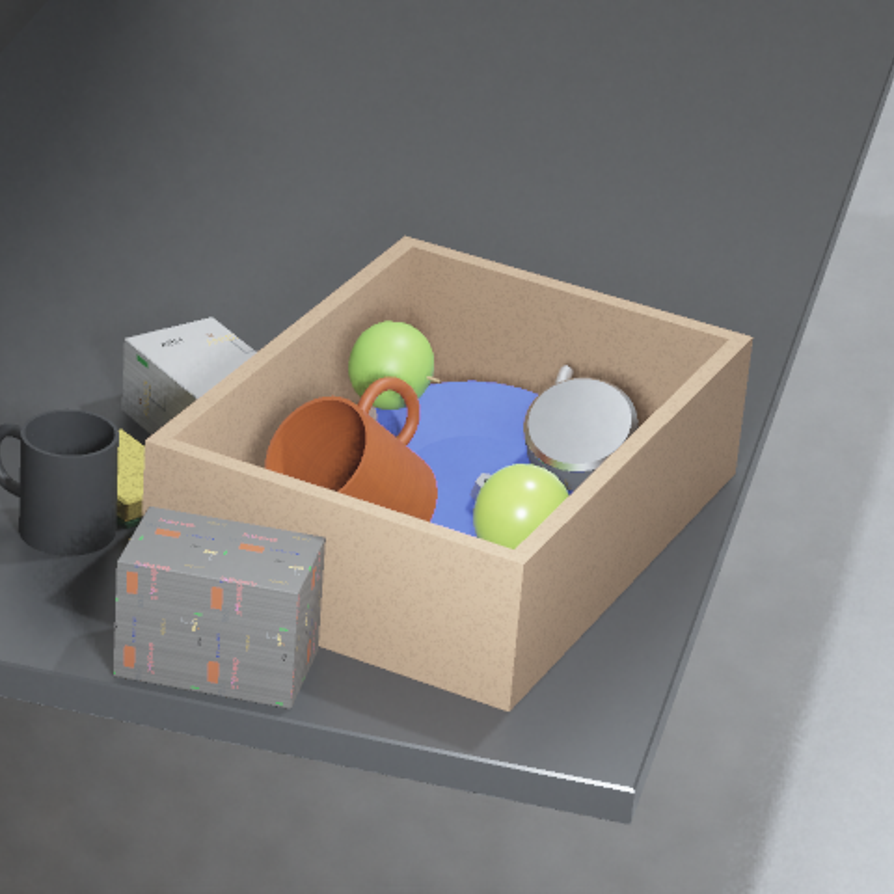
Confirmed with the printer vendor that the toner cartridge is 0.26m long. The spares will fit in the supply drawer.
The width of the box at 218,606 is 0.14m.
